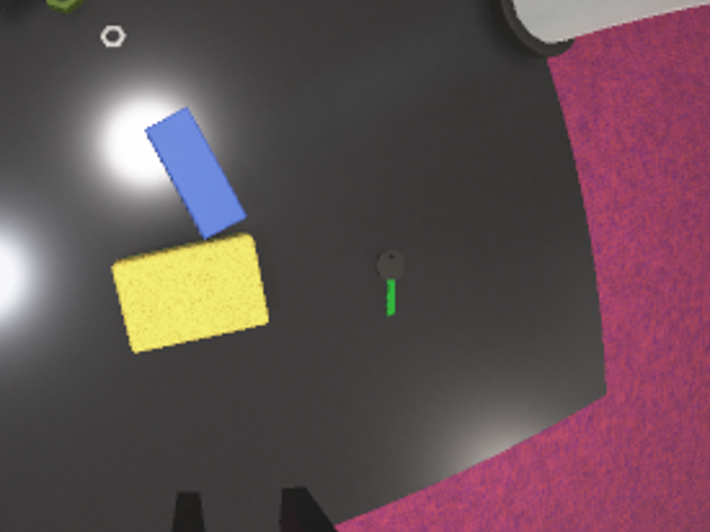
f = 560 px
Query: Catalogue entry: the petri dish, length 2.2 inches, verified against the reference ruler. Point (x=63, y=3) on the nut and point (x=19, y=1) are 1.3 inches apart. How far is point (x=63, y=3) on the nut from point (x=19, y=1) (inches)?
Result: It's 1.3 inches, as stated.
